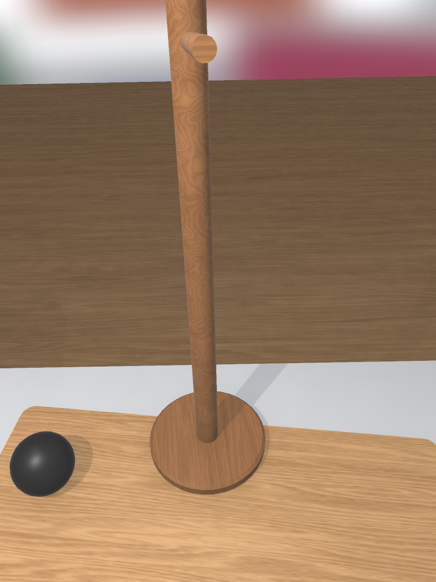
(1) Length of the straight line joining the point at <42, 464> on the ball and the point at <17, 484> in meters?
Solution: 0.03 m
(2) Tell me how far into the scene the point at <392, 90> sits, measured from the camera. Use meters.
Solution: The depth is 4.083 m.
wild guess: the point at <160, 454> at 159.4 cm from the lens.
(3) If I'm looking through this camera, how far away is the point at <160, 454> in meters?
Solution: Looks like 0.467 m.
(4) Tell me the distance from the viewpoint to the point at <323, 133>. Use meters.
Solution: Looks like 3.344 m.
